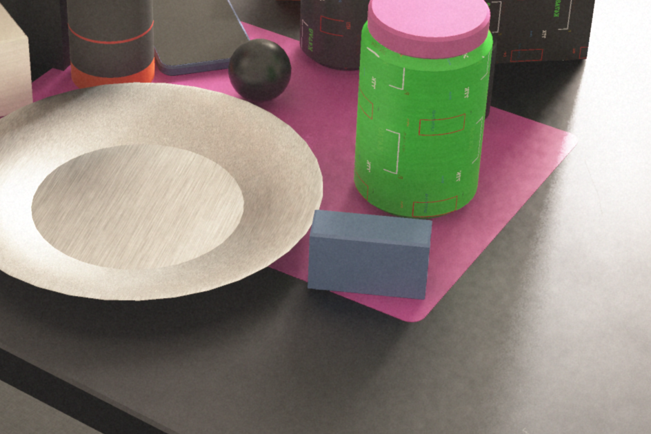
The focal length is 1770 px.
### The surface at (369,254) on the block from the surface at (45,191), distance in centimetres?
Measured in 3D, the distance from the surface at (369,254) on the block to the surface at (45,191) is 22 cm.

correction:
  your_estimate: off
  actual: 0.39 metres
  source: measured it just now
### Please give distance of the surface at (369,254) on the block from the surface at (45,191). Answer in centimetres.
As the crow flies, the surface at (369,254) on the block to the surface at (45,191) is 39 cm.

